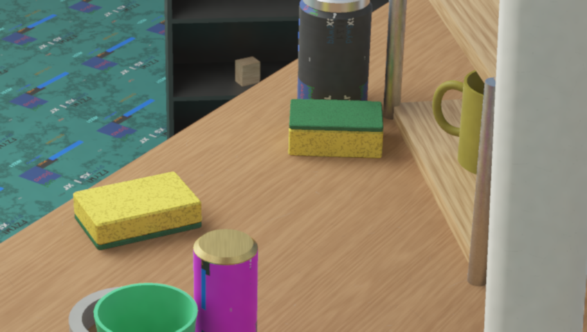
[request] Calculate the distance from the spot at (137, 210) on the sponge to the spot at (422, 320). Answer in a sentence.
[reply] The vector from the spot at (137, 210) on the sponge to the spot at (422, 320) has a length of 30.7 cm.
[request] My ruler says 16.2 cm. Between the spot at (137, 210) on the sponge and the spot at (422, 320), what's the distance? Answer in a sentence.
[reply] The spot at (137, 210) on the sponge and the spot at (422, 320) are 16.2 cm apart.
